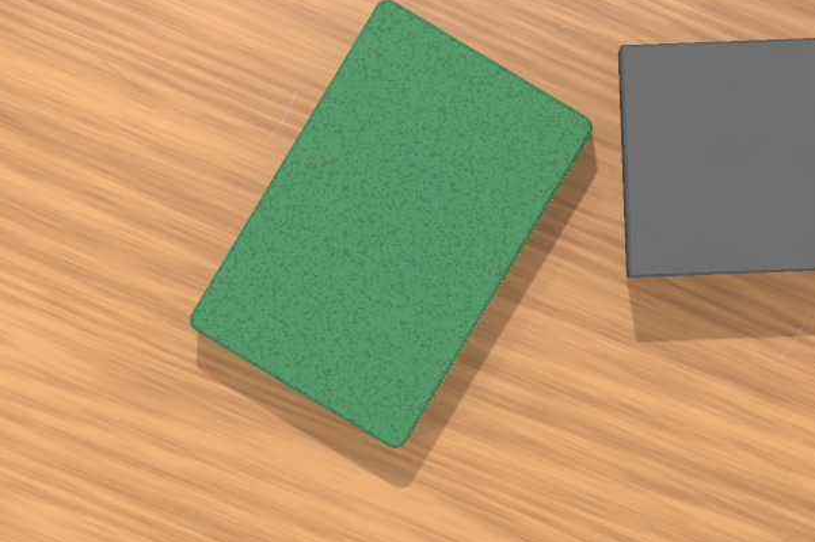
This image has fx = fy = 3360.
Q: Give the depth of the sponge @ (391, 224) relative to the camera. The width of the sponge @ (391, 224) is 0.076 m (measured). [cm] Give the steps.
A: True size = 7.6 cm (as stated)
Edges: (285, 160), (498, 287)
Size in pixels = √((498 - 285)² + (287 - 160)²) = 248 px
Depth = focal length × true size / size in pixels = 3360 × 7.6 / 248 = 103.0 cm
